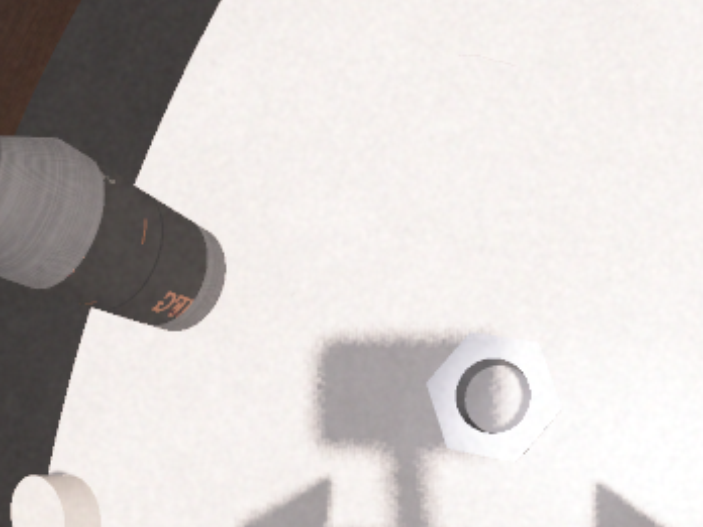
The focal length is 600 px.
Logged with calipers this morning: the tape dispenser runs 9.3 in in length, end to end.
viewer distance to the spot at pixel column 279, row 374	9.1 in
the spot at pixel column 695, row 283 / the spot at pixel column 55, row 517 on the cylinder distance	10.8 in
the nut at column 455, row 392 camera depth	7.3 in
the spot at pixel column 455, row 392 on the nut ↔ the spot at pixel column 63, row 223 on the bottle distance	5.2 in
